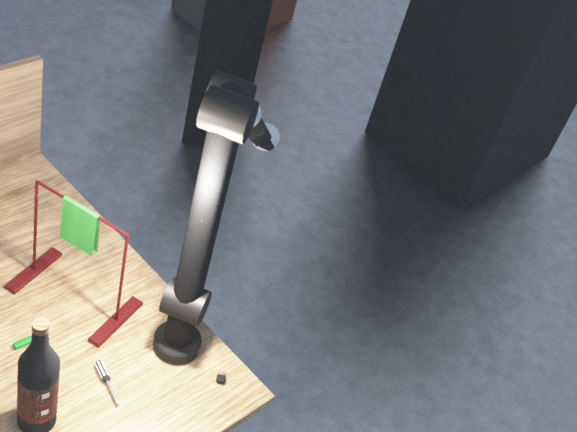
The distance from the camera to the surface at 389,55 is 4.33 m.
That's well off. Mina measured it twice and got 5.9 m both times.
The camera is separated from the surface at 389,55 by 5.9 m.
